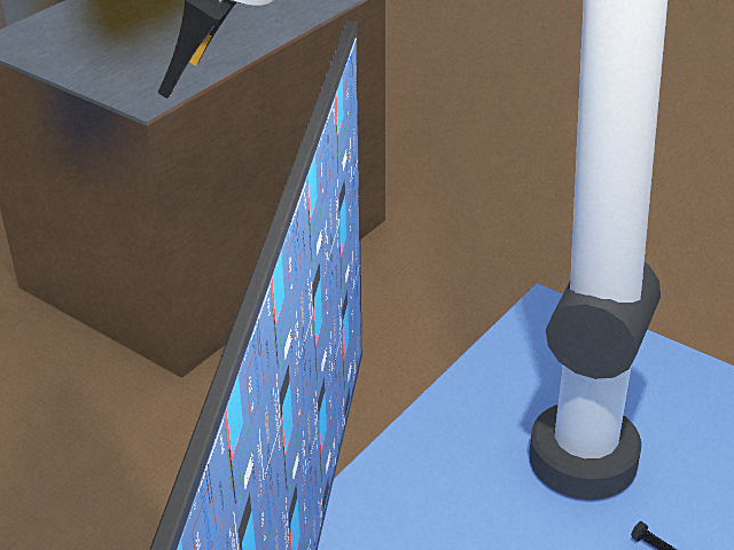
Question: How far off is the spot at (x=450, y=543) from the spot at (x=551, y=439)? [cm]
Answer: about 13.8 cm

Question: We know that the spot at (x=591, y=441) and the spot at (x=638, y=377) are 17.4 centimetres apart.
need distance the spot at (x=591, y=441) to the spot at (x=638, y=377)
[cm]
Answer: 17.4 cm

